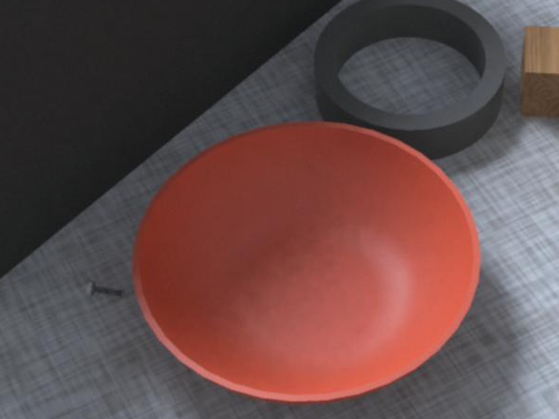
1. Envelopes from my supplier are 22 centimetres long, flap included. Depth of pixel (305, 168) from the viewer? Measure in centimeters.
73.4 centimetres
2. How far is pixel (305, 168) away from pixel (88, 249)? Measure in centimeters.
10.9 centimetres
